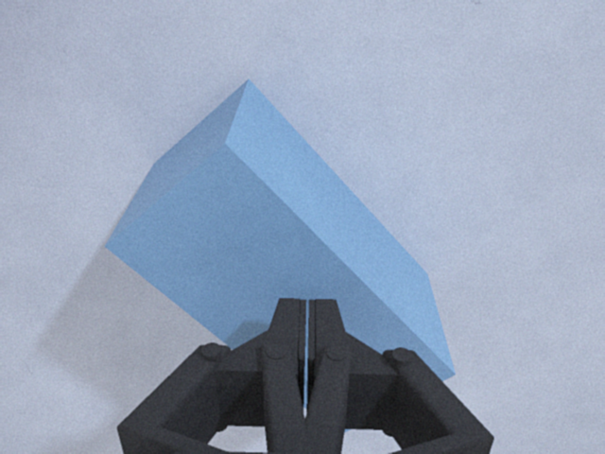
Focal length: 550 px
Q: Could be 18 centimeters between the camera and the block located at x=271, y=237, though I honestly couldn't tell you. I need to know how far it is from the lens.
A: ~14.9 centimeters
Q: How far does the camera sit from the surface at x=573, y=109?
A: ~18.3 centimeters
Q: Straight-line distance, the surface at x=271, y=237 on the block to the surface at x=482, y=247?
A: ~10.1 centimeters
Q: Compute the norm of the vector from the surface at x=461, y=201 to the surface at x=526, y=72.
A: ~5 centimeters
